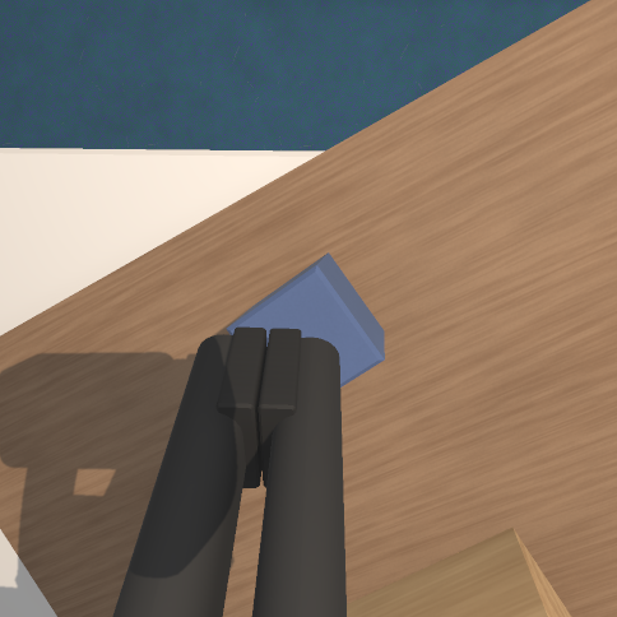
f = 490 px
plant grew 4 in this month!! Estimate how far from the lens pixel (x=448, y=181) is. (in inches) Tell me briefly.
About 6.1 in.
